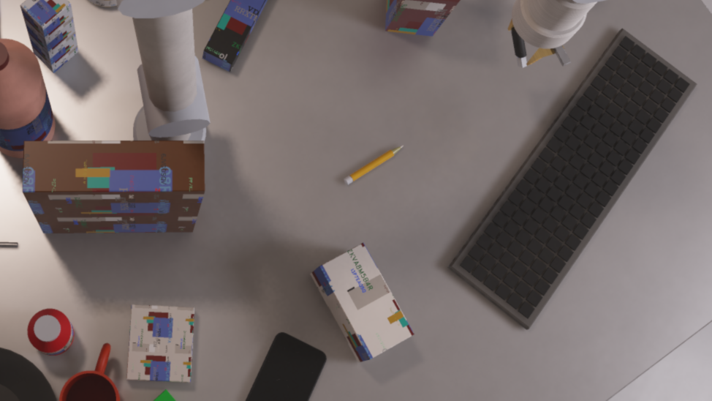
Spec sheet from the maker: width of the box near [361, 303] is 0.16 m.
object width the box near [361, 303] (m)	0.16
